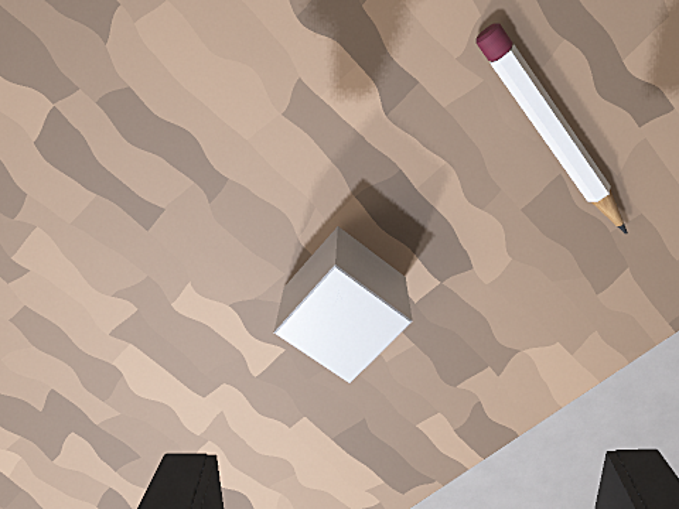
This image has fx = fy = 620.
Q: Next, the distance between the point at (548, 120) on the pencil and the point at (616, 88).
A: roughly 1.1 inches
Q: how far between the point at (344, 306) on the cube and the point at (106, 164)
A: roughly 3.9 inches
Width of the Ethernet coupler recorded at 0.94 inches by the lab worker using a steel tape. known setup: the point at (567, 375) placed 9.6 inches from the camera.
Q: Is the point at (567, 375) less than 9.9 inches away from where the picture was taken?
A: yep
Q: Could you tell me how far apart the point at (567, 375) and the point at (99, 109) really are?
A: roughly 7.8 inches
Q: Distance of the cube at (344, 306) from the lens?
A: roughly 7.7 inches
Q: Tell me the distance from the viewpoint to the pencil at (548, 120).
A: roughly 7.6 inches
